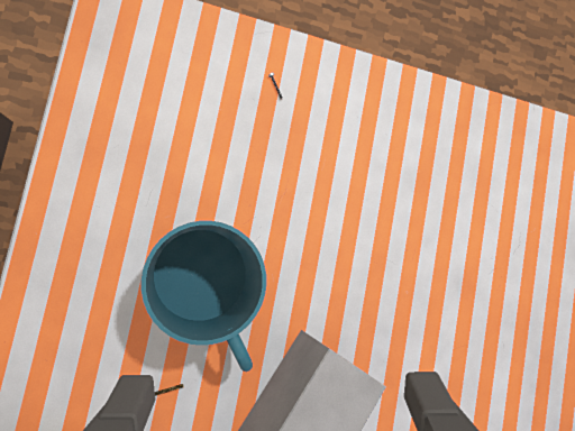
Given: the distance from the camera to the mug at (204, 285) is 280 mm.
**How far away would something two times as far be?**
560 mm

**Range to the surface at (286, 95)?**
304 mm

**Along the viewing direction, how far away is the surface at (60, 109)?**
271 mm

